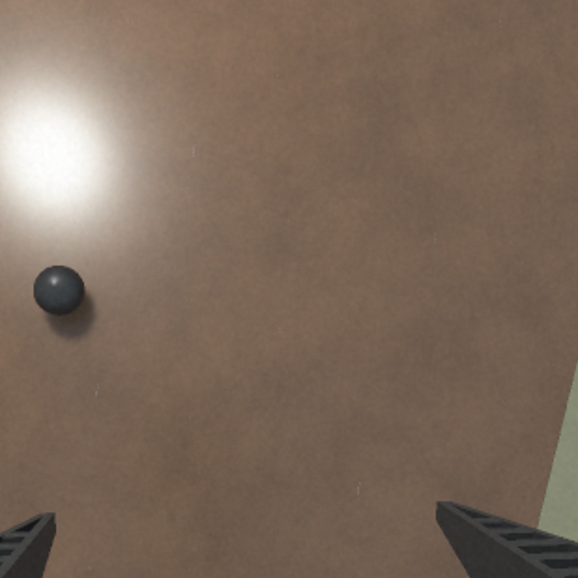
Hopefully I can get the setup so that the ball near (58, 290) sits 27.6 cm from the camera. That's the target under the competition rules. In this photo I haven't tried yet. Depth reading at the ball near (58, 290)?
37.5 cm
